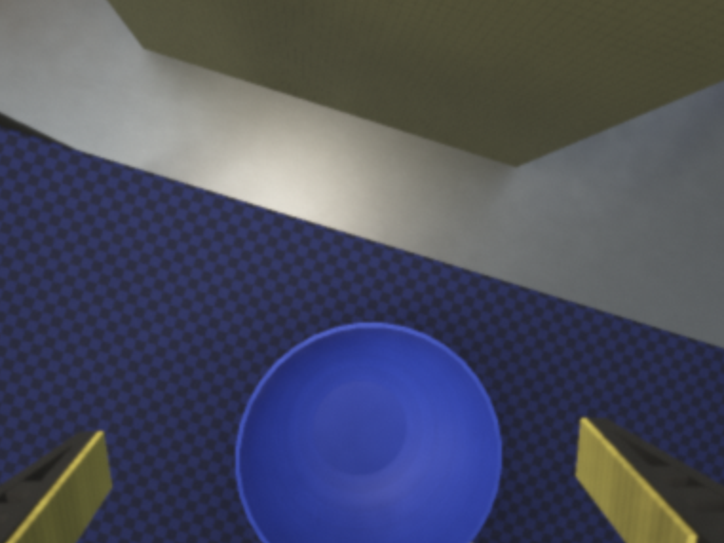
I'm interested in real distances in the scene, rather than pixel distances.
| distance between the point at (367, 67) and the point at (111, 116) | 26.3 inches |
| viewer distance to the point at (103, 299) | 14.9 inches |
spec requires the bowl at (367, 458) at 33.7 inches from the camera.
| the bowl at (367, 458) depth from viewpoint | 16 inches |
